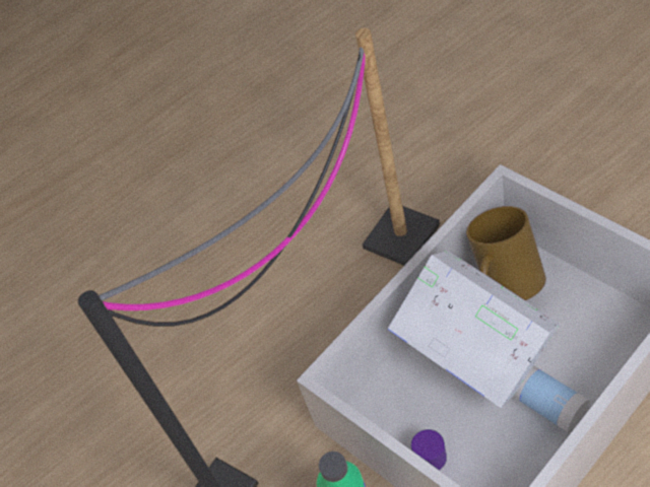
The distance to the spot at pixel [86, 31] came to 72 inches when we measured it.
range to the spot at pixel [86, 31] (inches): 72
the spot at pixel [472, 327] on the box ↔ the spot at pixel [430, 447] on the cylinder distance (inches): 6.1
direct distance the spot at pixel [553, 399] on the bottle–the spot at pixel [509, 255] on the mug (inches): 7.4
